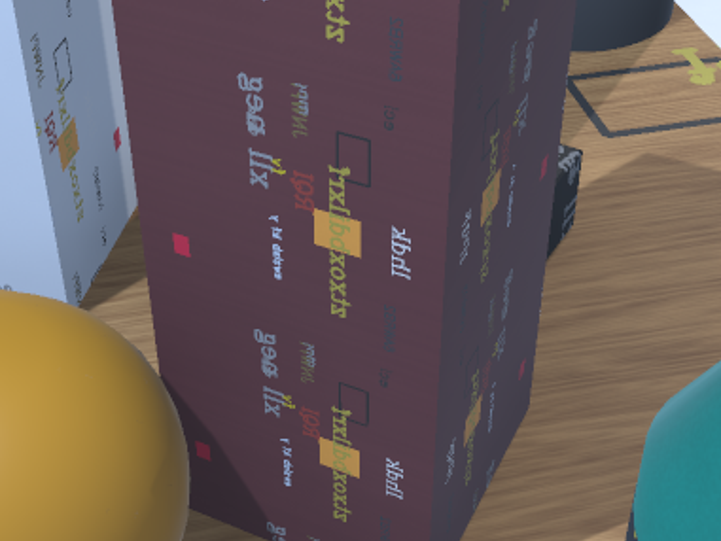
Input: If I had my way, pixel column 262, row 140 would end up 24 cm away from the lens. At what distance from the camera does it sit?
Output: Estimated at 22.3 cm.
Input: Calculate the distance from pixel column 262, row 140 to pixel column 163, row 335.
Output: ~6.4 cm
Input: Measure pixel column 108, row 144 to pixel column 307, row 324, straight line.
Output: About 14.5 cm.
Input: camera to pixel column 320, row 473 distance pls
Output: About 27.2 cm from the camera.
